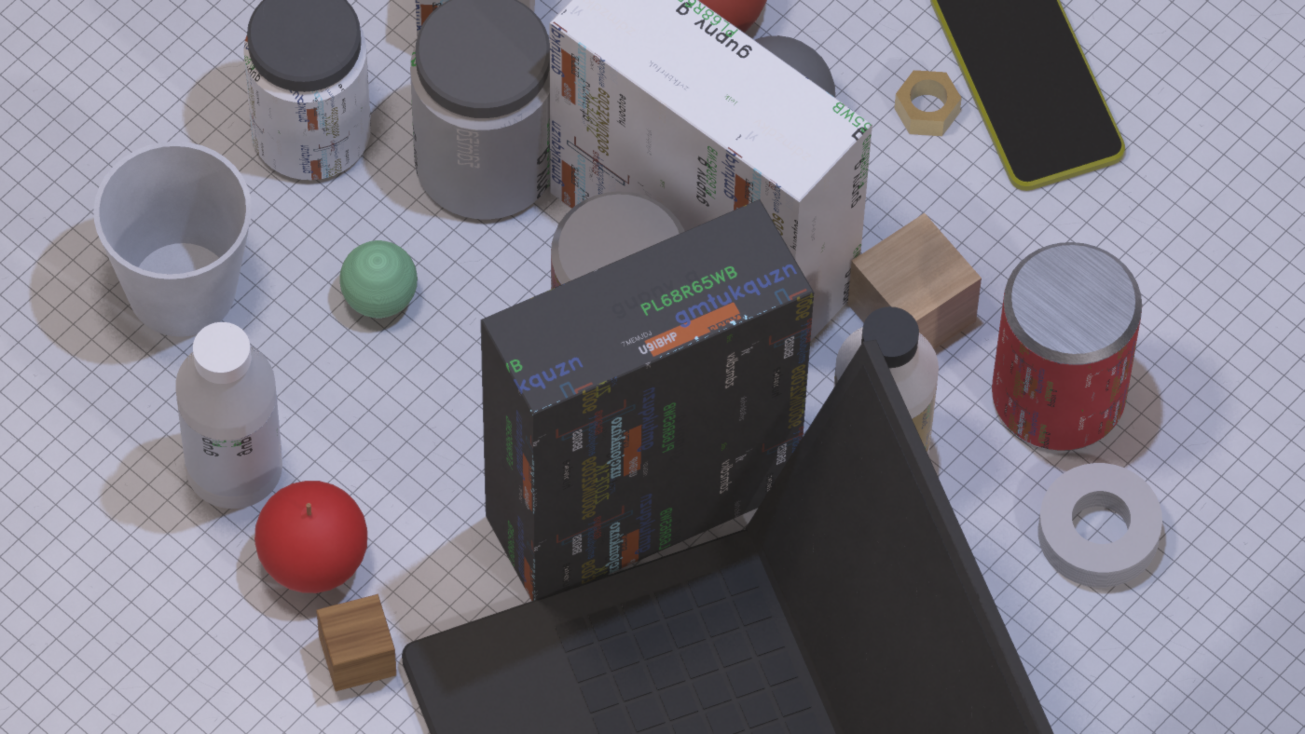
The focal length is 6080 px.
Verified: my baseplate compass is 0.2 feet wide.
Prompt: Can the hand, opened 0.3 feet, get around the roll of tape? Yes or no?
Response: yes

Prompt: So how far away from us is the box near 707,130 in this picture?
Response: 10.5 feet or so.

